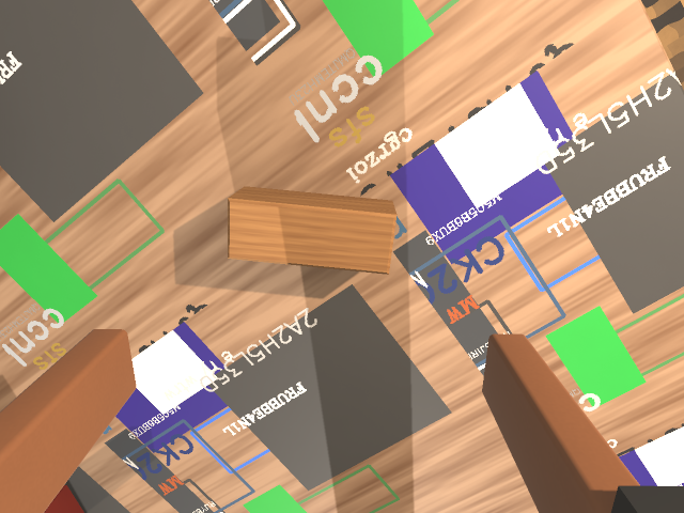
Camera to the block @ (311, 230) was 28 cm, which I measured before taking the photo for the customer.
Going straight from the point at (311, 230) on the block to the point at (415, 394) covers 18 cm.
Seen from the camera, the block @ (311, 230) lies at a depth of 28 cm.
